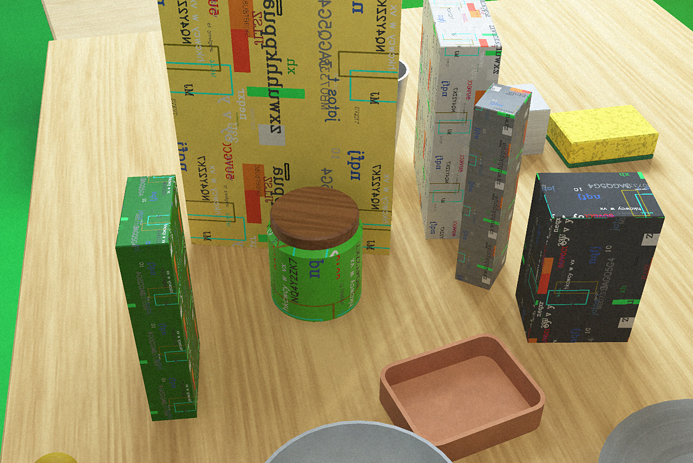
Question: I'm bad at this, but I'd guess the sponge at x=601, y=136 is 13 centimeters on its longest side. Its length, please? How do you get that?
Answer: Depth ≈ 103.5 cm
Edges: (548, 142), (656, 130)
Apparent size = √((656 − 548)² + (142 − 130)²) = 109 px
Focal length ≈ 840 px
Actual size = depth × apparent size ÷ focal length = 103.5 × 109 ÷ 840 = 13.4 cm
